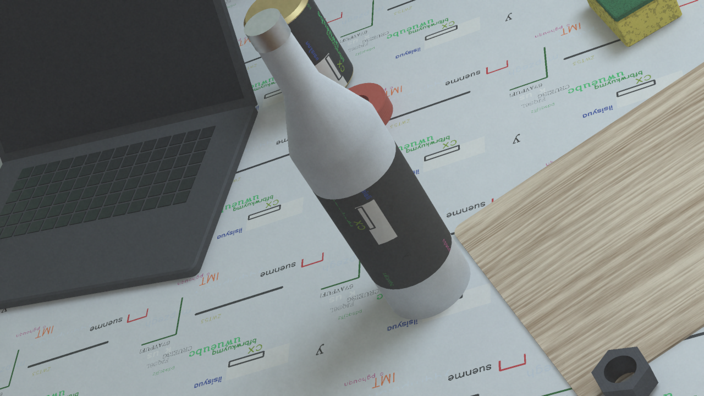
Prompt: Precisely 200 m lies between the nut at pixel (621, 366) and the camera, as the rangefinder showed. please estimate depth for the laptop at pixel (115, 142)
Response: around 1.631 m

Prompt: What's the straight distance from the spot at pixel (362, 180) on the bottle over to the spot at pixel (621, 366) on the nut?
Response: around 0.239 m

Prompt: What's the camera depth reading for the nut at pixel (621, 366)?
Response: About 1.086 m, going by the photo. Is 200 m a typo?

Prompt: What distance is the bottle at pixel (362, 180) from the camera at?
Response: around 1.133 m

